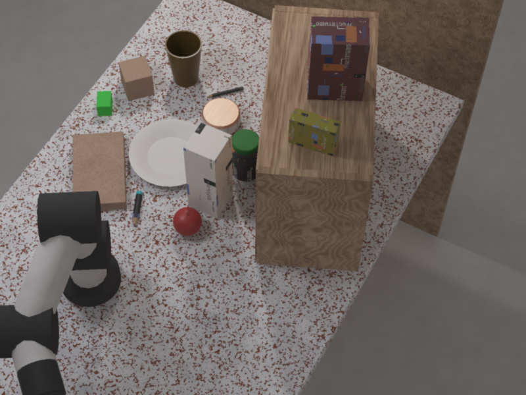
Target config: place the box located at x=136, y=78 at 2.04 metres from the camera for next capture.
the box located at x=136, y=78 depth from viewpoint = 2.38 metres
